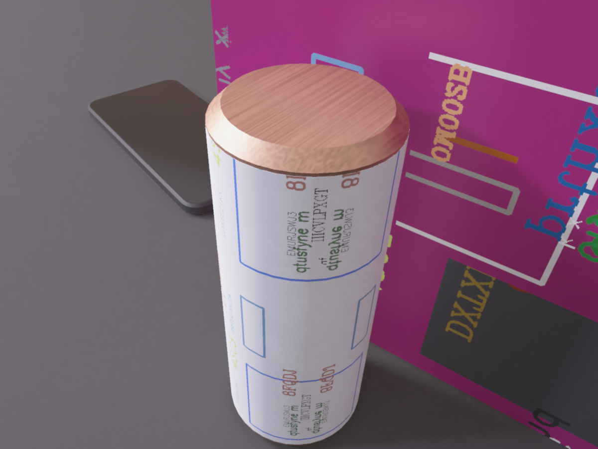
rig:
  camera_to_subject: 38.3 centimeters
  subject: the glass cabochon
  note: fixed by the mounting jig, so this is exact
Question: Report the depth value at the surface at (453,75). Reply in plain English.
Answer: The depth is 15.1 centimeters.

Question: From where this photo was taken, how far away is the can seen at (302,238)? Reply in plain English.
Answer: Looks like 13 centimeters.

